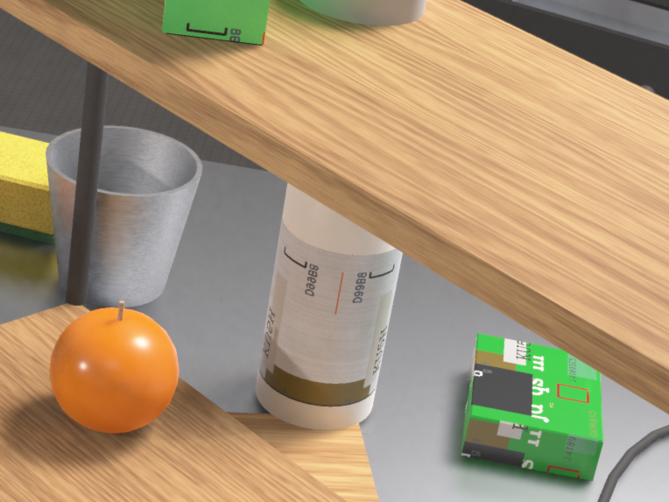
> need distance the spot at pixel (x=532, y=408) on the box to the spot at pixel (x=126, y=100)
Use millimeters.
about 2036 millimetres
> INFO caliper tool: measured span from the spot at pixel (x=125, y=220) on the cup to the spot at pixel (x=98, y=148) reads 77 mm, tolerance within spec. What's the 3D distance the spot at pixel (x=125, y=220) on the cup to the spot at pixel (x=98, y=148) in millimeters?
77 millimetres
